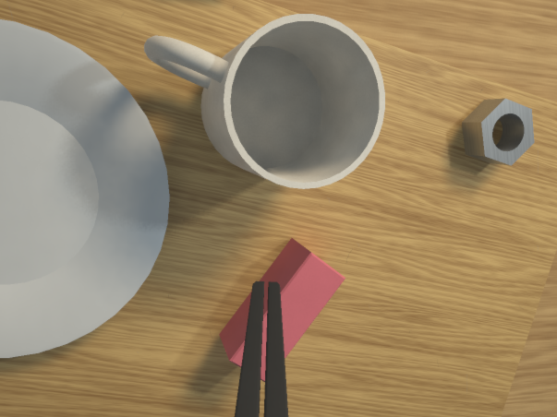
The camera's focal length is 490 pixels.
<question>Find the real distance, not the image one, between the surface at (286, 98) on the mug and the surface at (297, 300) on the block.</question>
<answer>120 mm</answer>
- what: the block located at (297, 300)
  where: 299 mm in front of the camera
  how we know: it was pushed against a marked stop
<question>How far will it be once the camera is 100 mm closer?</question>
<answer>199 mm</answer>
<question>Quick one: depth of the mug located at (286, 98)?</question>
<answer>314 mm</answer>
